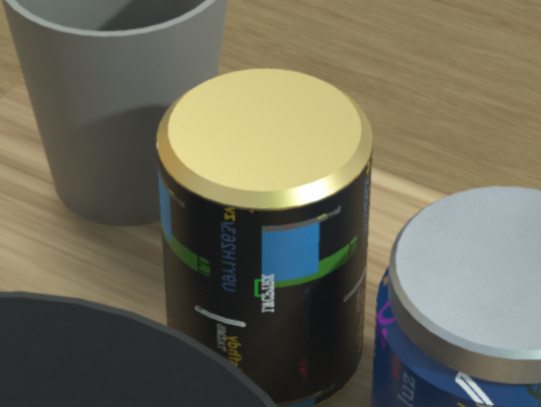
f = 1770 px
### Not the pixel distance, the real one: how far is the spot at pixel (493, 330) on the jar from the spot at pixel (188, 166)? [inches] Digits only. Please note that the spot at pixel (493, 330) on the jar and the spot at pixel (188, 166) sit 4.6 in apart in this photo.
4.6

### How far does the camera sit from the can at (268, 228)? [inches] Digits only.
23.1

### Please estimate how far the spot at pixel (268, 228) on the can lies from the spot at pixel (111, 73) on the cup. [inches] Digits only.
4.5

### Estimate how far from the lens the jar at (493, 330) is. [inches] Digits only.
21.7

